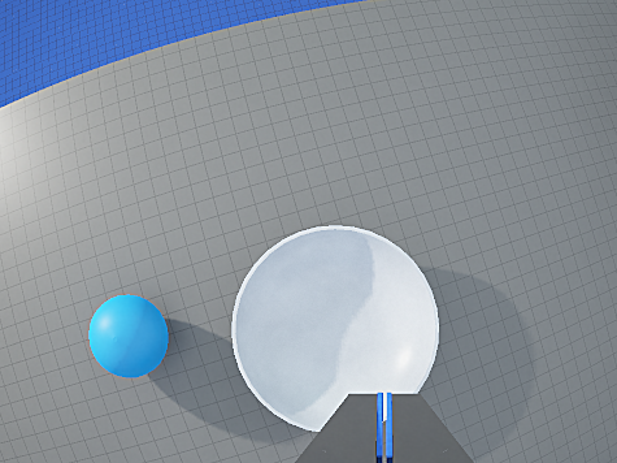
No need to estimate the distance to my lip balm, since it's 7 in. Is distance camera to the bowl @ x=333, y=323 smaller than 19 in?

Yes

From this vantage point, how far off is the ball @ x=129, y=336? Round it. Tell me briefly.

Depth: 13 in.

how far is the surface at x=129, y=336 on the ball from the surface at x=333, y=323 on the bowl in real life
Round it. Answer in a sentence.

It's about 7 in.

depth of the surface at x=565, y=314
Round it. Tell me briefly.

Estimated at 17 in.

